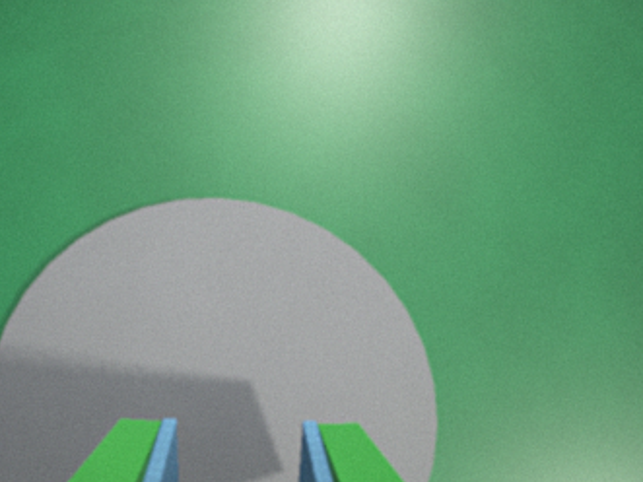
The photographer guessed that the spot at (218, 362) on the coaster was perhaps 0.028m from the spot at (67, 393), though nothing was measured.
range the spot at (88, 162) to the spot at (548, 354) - 0.126m
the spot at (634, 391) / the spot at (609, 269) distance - 0.034m
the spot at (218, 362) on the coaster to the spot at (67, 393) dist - 0.034m
